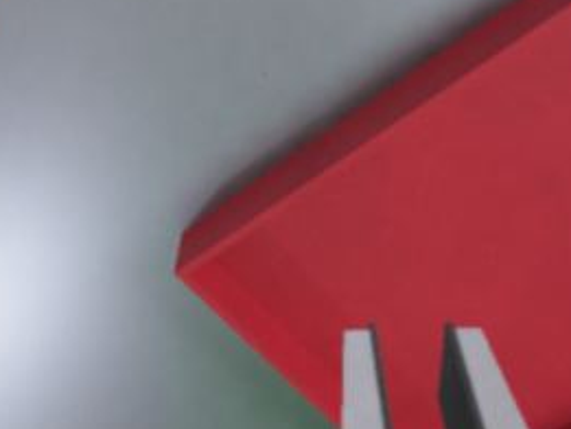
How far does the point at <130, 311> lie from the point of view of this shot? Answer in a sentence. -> The point at <130, 311> has a depth from the camera of 0.273 m.
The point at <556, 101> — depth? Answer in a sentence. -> The point at <556, 101> is at a depth of 0.226 m.
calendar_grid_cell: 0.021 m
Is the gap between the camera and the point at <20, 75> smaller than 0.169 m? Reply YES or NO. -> NO.
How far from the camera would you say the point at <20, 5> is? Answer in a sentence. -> The range from the camera to the point at <20, 5> is 0.211 m.
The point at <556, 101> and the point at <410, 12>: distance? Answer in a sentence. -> The point at <556, 101> and the point at <410, 12> are 0.056 m apart.
